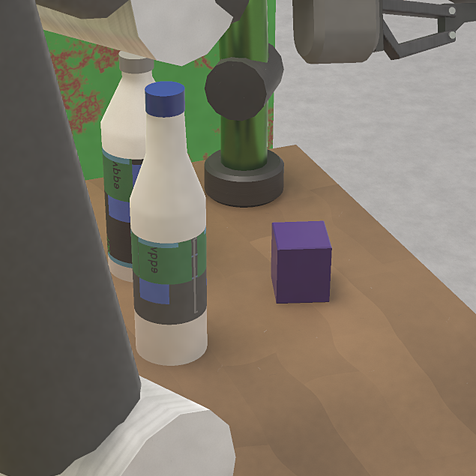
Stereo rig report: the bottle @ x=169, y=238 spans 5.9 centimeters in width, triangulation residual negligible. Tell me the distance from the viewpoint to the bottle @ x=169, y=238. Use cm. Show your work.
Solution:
Real size = 5.9 cm (your figure)
Edge pixels: (130, 223), (205, 222)
Size in the image = √((205 - 130)² + (223 - 222)²) = 75 px
Focal length ≈ 1210 px
Distance from the camera = focal length × real size / size in the image = 1210 × 5.9 / 75 = 95.2 cm
